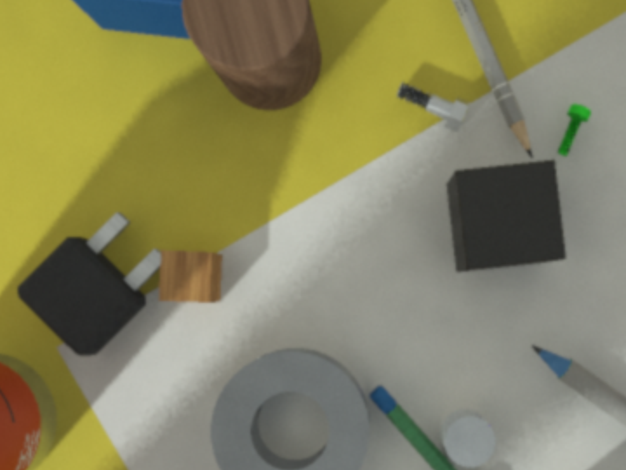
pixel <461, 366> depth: 31.3 centimeters
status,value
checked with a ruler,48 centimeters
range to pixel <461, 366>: 48 centimeters
